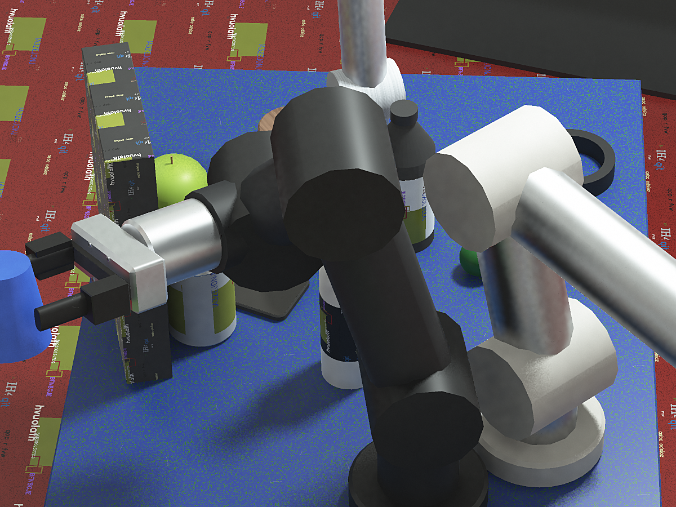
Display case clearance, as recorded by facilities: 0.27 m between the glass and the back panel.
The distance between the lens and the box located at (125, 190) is 2.39 m.
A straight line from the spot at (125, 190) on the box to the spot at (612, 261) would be 0.49 m long.
